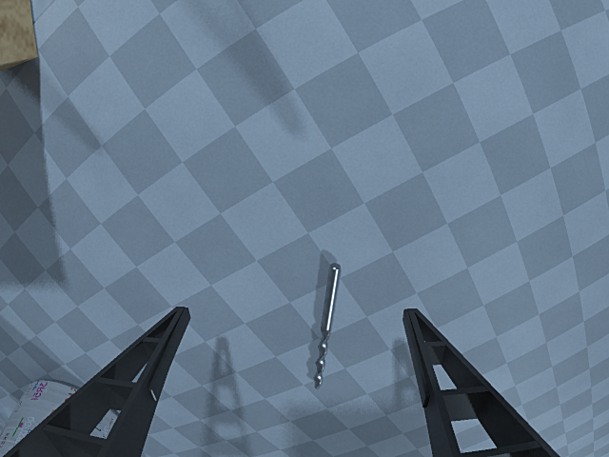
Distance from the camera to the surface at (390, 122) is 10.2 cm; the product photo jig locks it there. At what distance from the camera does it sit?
10.2 cm
